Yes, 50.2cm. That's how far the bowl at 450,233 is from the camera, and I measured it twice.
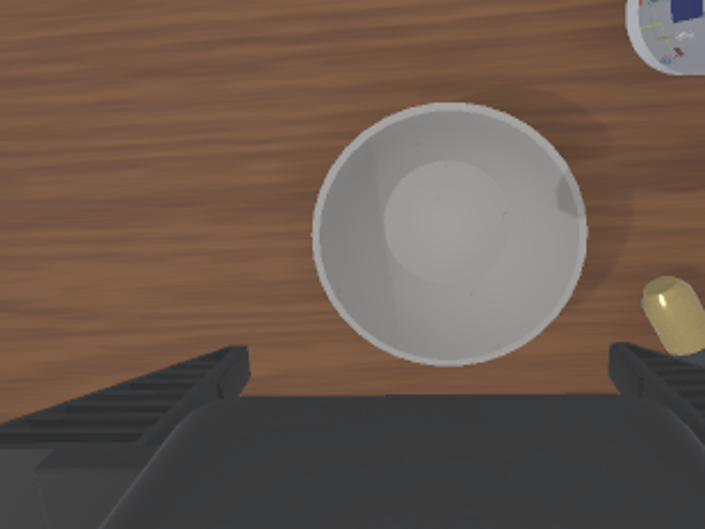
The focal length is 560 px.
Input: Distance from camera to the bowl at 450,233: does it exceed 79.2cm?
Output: No.
